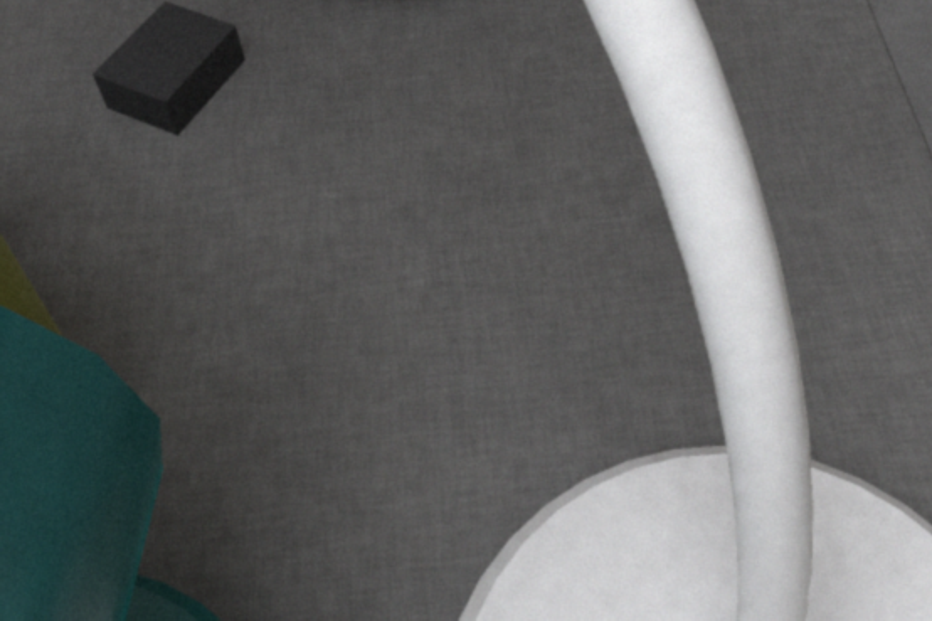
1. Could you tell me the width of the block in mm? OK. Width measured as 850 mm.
850 mm can't be right. It looks like about 48 mm.
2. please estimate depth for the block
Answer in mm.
~429 mm
